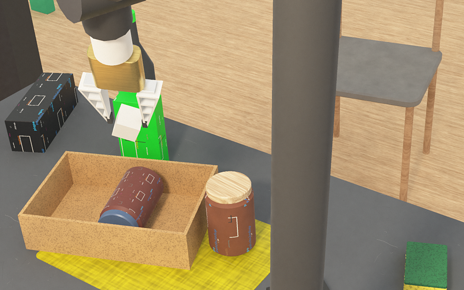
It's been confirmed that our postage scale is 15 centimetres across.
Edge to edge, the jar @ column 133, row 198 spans 7.6 centimetres.
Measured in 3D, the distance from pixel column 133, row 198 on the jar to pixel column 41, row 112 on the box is 38.6 centimetres.
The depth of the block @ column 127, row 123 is 108.1 centimetres.
